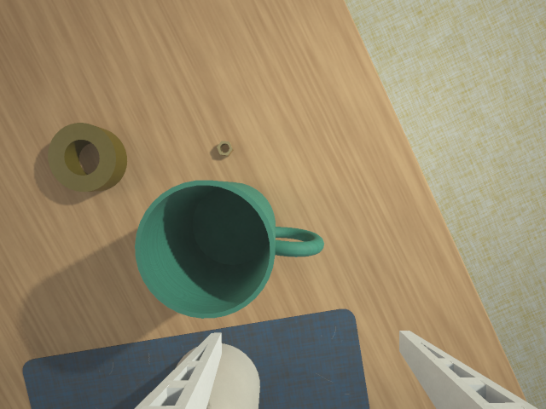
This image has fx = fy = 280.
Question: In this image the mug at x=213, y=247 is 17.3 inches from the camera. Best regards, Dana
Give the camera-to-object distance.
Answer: 17.3 inches

